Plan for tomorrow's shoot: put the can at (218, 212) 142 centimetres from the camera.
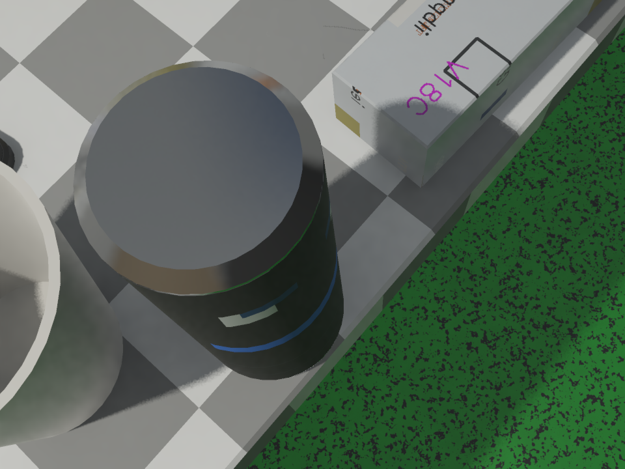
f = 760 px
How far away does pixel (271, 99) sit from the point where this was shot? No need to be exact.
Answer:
Around 16 centimetres.
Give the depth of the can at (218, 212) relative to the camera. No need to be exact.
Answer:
It's 15 centimetres away.
